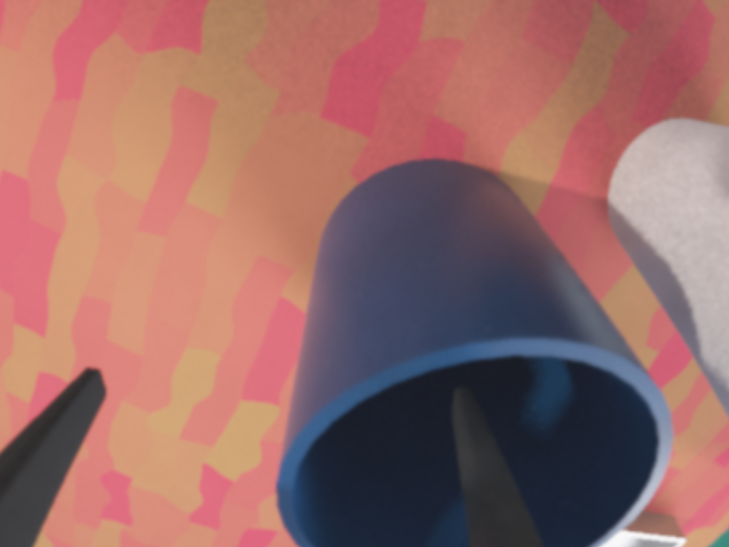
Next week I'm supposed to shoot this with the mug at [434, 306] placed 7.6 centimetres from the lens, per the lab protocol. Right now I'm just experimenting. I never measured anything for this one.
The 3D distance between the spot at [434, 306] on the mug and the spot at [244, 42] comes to 10.7 centimetres.
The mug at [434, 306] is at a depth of 8.9 centimetres.
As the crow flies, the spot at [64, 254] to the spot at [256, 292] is 7.7 centimetres.
